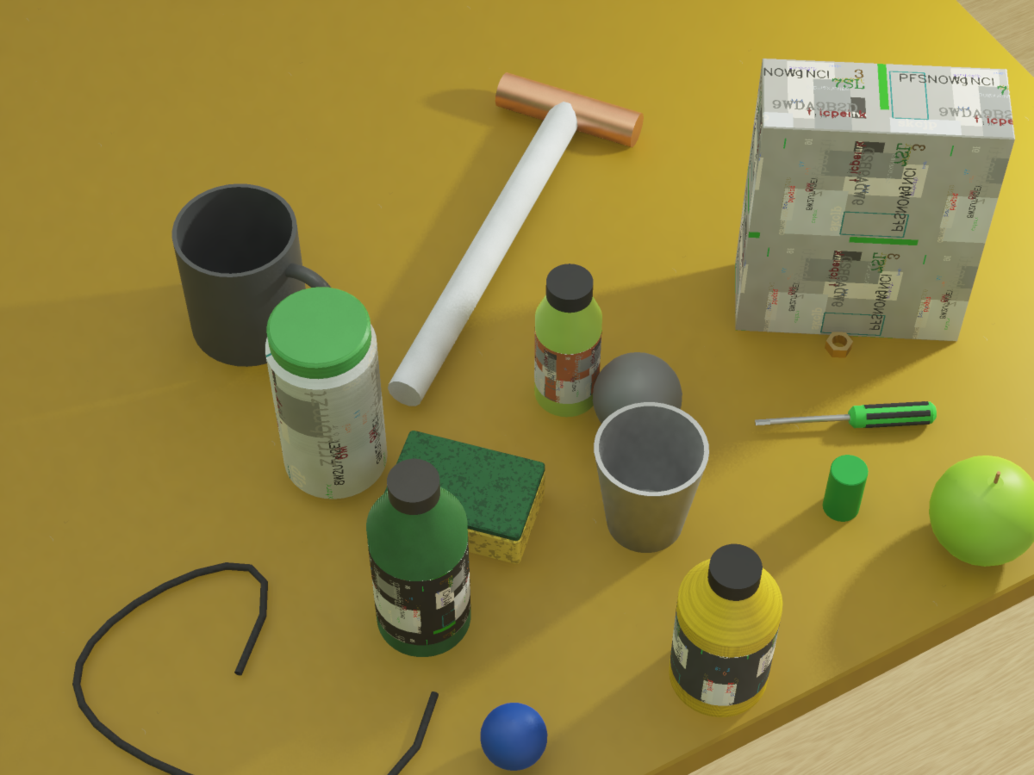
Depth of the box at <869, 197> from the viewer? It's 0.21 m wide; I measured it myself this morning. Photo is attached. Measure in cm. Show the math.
True span ≈ 21.0 cm (given)
Edge pixels: (744, 193), (995, 206)
Span in pixels = √((995 - 744)² + (206 - 193)²) = 251 px
Focal length ≈ 1960 px
Depth = focal length × true span / span in pixels = 1960 × 21.0 / 251 = 164.0 cm
